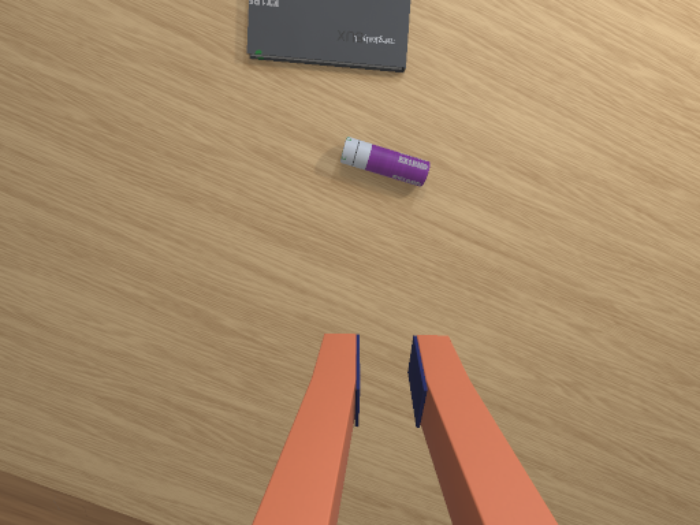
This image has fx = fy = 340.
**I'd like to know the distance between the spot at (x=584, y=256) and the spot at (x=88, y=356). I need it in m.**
0.44 metres

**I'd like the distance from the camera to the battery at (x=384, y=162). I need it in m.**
0.27 metres

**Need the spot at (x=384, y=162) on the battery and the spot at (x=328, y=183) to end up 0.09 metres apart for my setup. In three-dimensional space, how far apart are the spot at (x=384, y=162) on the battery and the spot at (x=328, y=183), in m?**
0.05 metres

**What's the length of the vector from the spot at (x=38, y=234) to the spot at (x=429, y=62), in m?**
0.35 metres

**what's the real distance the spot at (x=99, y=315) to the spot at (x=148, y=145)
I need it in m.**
0.15 metres

